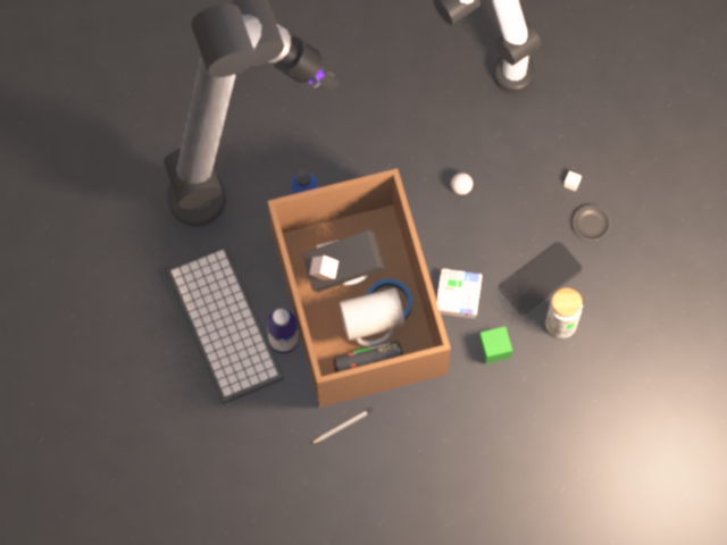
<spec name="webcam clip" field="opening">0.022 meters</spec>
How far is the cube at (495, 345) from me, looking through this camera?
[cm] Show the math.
Physical span ≈ 5.3 cm
Edge pixels: (482, 348), (509, 341)
Span in the image = √((509 - 482)² + (348 - 341)²) = 28 px
Focal length ≈ 2250 px
Distance = focal length · physical span / span in the image = 2250 · 5.3 / 28 = 425.9 cm
